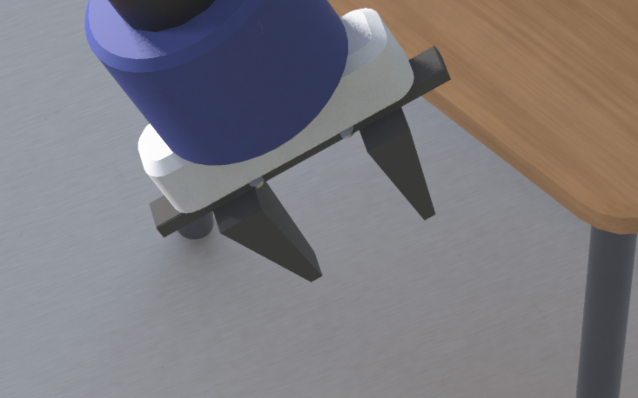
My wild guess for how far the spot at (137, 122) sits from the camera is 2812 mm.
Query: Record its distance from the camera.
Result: 2782 mm.
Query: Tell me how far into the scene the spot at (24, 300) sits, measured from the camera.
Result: 2701 mm.
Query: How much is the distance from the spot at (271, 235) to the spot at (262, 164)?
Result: 30 mm.
